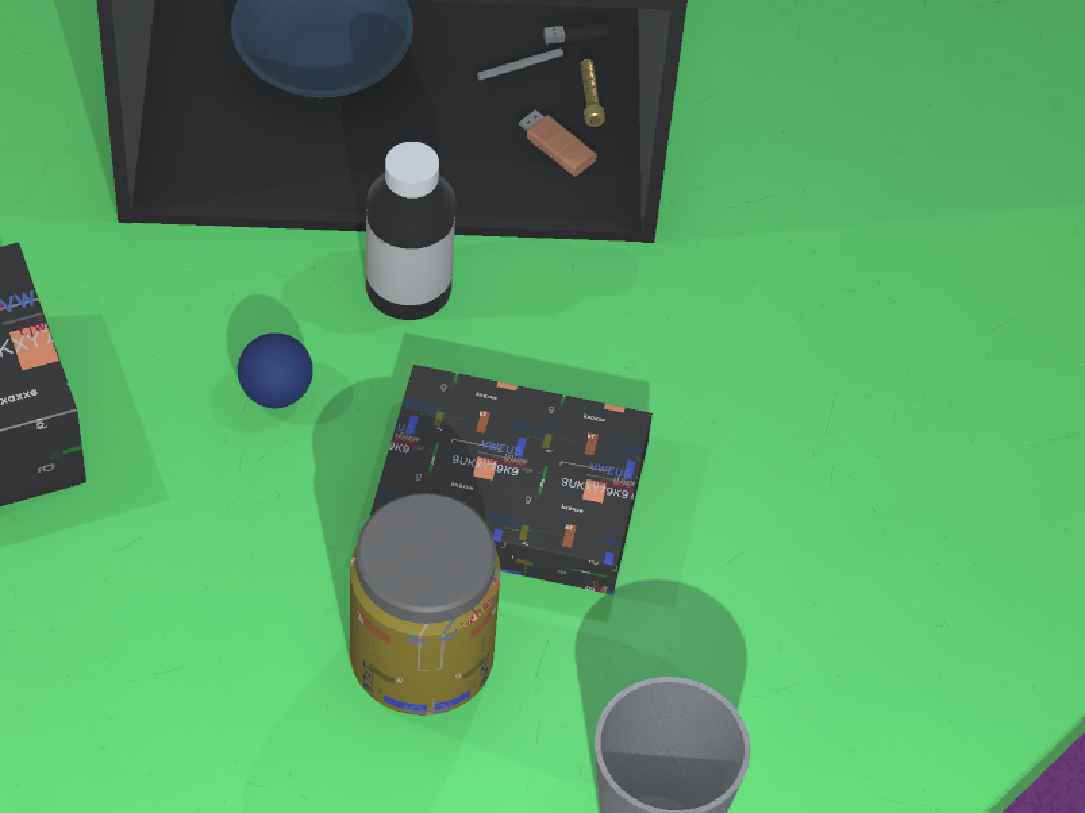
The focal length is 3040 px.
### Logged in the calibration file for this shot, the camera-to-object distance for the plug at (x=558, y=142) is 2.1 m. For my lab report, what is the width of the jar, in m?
0.09

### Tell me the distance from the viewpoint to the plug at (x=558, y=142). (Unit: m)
2.1

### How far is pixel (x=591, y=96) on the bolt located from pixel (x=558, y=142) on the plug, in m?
0.05

